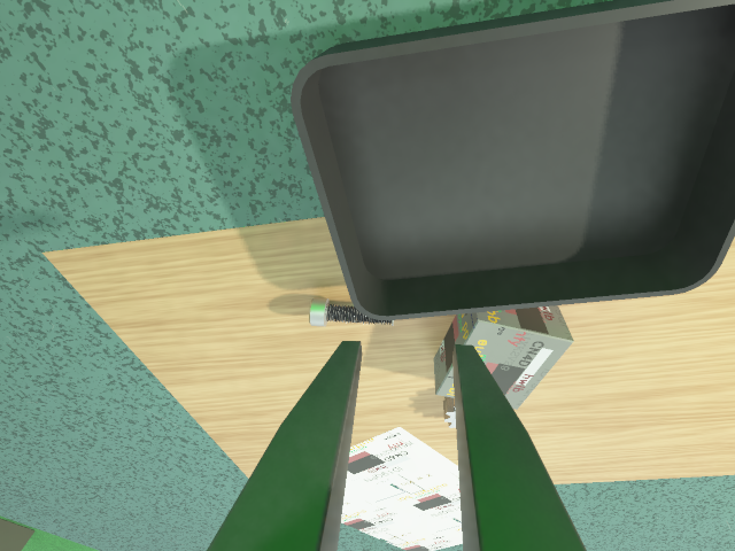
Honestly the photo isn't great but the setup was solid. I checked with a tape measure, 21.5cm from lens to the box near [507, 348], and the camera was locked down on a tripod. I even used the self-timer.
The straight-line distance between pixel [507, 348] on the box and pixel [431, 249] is 7.6cm.
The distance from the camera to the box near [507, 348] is 21.5cm.
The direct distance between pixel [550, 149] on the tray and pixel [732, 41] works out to 7.9cm.
